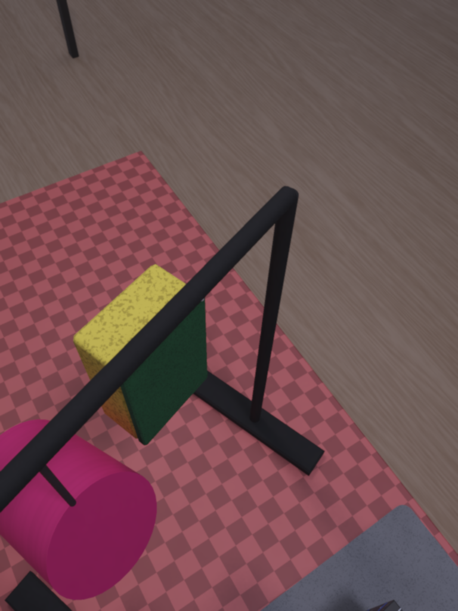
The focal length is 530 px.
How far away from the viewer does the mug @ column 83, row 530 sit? Around 28.6 centimetres.
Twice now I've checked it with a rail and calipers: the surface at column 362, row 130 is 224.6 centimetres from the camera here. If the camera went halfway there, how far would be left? That would be 112.3 centimetres.
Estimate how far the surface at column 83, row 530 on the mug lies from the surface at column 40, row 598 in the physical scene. Straight line: 25.6 centimetres.
